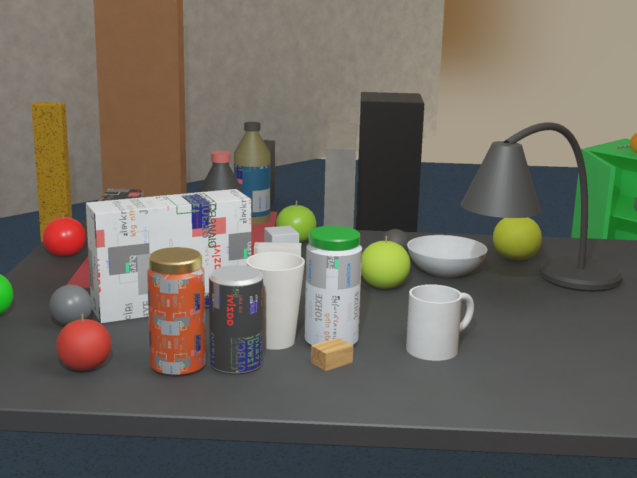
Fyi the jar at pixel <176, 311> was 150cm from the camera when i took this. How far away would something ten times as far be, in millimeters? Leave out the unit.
15000
